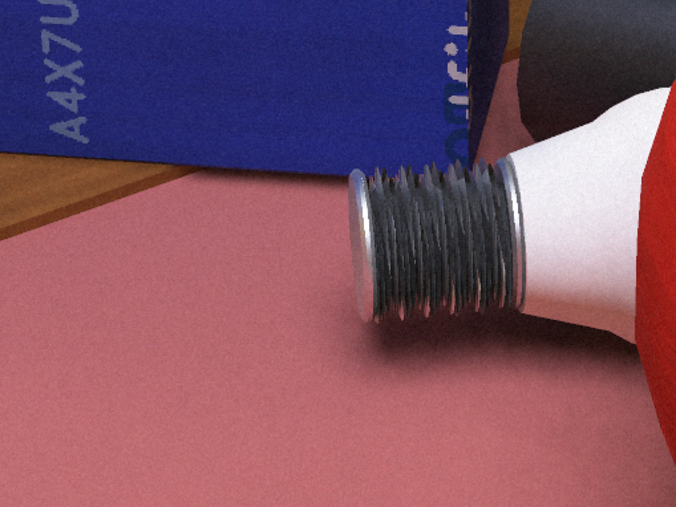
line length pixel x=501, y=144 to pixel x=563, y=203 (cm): 5.3
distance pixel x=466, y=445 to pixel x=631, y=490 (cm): 1.9
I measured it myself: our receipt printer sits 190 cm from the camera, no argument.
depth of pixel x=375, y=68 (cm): 36.2
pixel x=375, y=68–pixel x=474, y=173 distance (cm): 2.9
